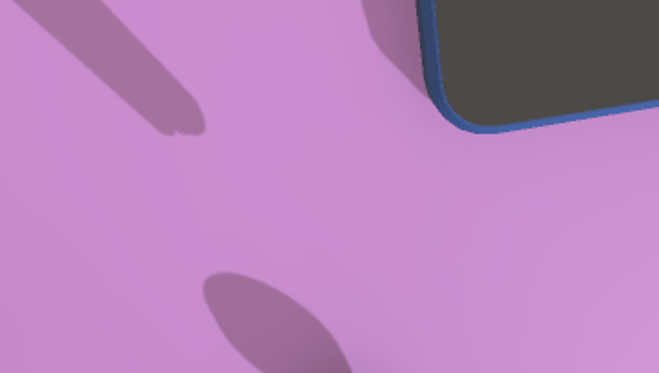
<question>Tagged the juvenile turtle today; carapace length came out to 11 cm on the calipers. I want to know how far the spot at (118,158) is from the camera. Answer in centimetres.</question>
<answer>16.6</answer>
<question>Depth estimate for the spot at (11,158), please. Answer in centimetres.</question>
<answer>16.4</answer>
